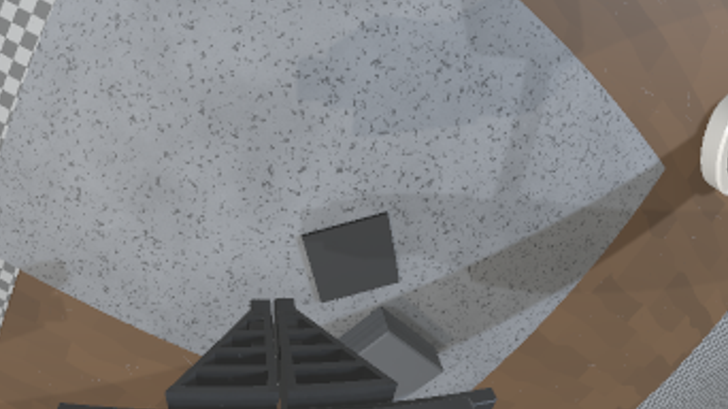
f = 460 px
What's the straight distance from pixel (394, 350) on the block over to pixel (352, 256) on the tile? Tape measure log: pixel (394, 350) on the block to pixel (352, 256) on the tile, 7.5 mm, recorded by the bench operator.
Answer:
It looks closer to 7.5 cm, so I'd double-check that 7.5 mm.
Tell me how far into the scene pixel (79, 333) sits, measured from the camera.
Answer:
29.6 cm.
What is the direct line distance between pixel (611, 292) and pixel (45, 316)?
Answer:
48.3 cm.
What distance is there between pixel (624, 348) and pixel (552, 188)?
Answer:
26 cm.
